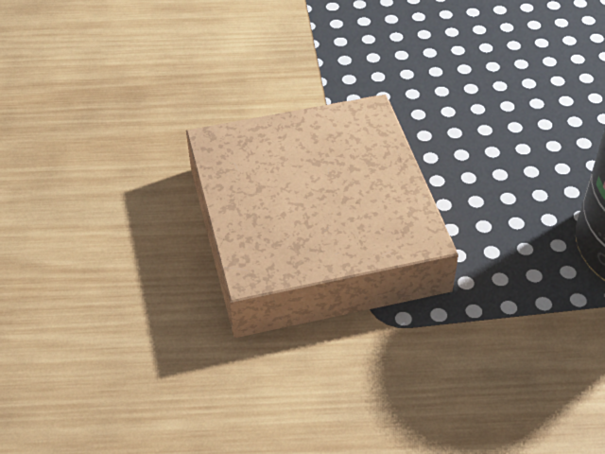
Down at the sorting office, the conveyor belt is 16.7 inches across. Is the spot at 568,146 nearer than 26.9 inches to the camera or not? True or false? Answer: true
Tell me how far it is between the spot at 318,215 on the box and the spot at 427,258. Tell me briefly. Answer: Roughly 2.3 inches in a straight line.
